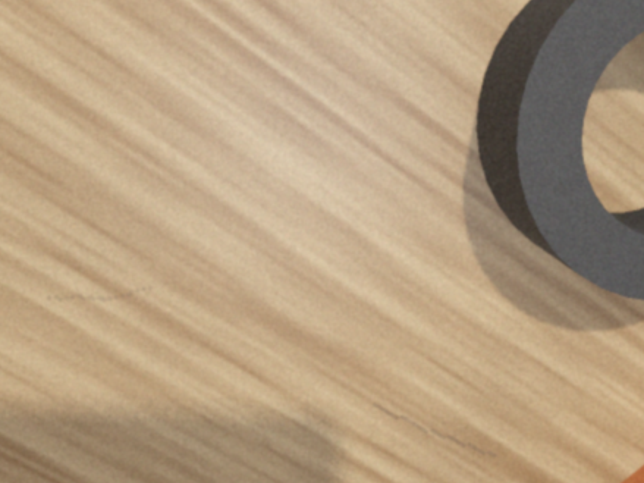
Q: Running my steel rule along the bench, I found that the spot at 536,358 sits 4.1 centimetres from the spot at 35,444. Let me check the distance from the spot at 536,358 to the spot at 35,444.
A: Straight line: 4.1 centimetres.
